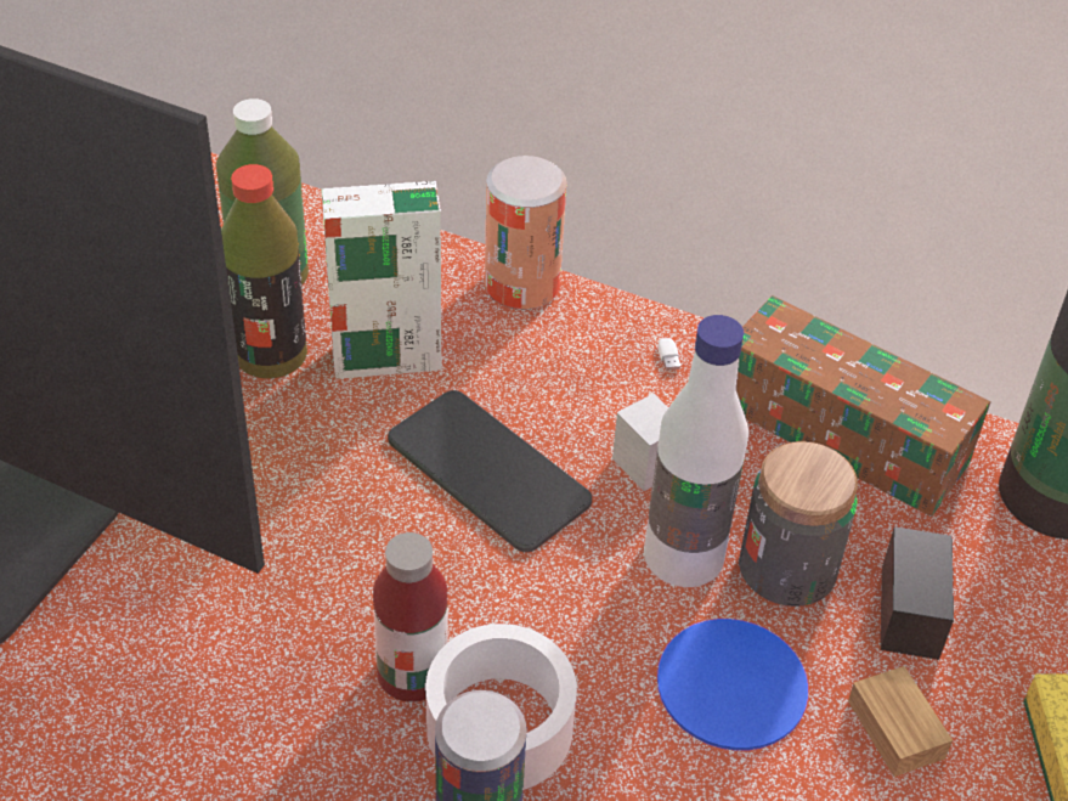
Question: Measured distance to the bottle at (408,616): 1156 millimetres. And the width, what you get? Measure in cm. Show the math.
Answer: Distance = 115.6 cm (from the question)
Edge pixels: (374, 617), (446, 617)
Size in the image = 446 - 374 = 72 px
Focal length ≈ 1580 px
True size = distance * size in the image / focal length = 115.6 * 72 / 1580 = 5.3 cm
